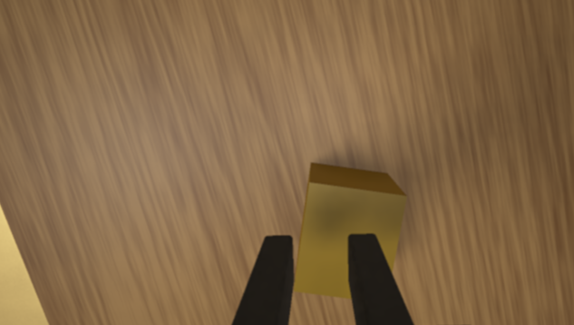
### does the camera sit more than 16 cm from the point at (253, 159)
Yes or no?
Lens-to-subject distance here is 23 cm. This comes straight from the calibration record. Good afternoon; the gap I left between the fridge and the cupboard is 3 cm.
Yes

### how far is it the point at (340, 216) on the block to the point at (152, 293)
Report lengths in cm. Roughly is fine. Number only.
14

